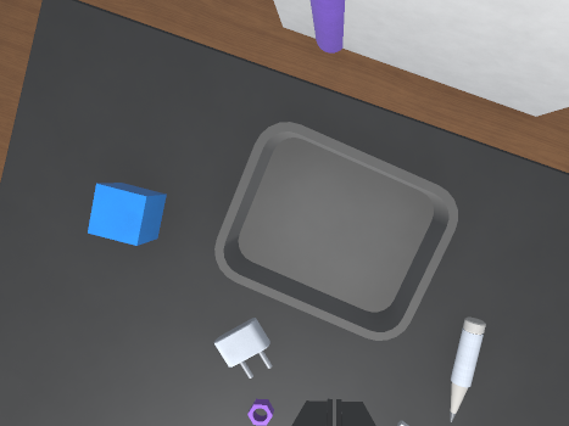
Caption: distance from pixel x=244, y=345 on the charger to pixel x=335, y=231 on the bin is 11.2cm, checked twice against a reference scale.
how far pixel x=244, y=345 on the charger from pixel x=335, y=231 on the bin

11.2cm

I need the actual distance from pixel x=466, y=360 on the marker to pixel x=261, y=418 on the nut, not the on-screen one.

roughly 17cm

